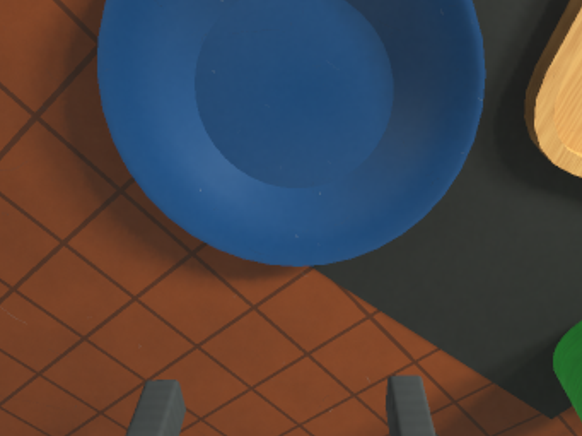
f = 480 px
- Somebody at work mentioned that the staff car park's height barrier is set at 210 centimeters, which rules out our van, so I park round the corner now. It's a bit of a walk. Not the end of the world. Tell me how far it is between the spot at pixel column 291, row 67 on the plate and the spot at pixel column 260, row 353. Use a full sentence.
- The segment joining the spot at pixel column 291, row 67 on the plate and the spot at pixel column 260, row 353 has a length of 16.6 centimeters.
